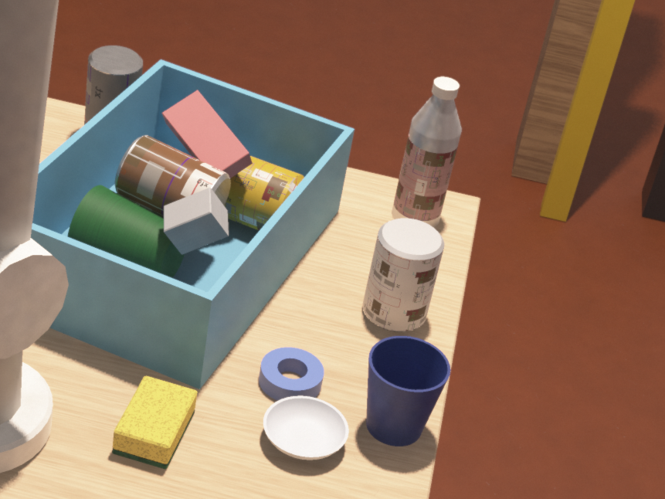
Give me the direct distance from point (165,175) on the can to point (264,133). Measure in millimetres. Approximately 220 millimeters
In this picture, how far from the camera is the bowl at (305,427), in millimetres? Approximately 1468 millimeters
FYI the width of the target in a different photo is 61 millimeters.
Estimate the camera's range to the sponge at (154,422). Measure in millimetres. Approximately 1402 millimeters
